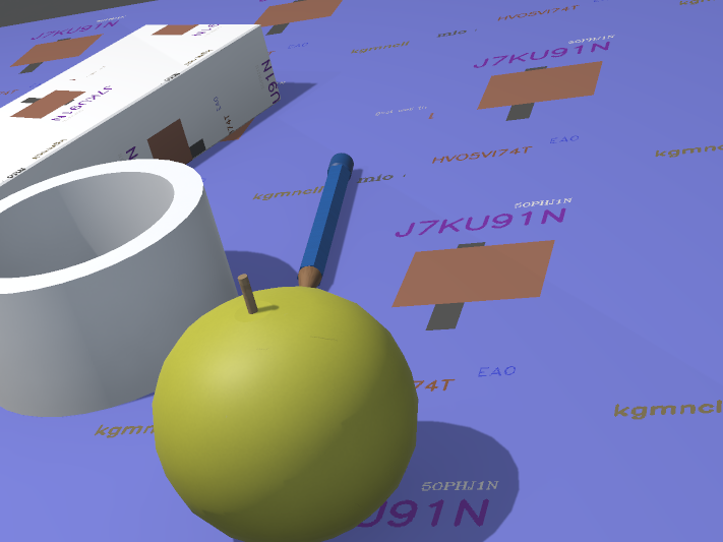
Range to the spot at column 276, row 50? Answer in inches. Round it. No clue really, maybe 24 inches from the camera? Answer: 29
